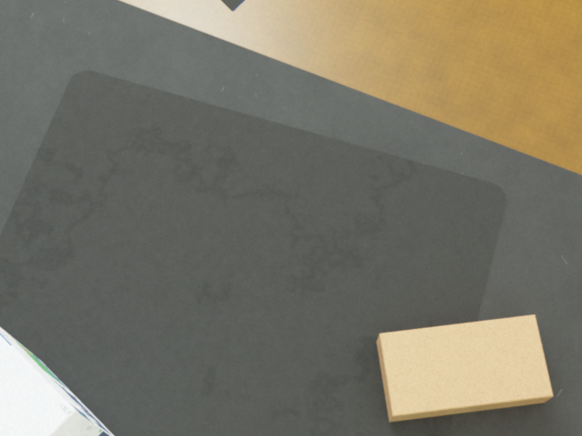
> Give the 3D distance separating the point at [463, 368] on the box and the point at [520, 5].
approx 1.07 metres
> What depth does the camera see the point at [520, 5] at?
Roughly 1.608 metres from the viewpoint.
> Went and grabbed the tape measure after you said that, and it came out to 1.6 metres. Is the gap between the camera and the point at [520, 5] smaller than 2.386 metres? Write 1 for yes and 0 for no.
1
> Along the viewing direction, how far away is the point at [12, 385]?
The camera is 0.547 metres from the point at [12, 385].
